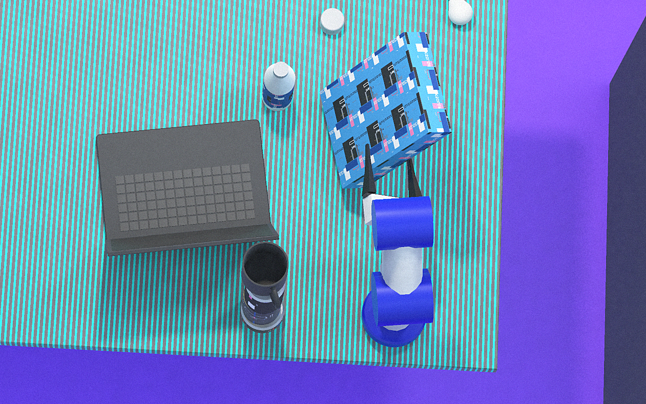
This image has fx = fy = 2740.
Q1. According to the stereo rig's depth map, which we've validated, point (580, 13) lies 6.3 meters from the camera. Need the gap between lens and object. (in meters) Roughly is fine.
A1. 6.3 meters

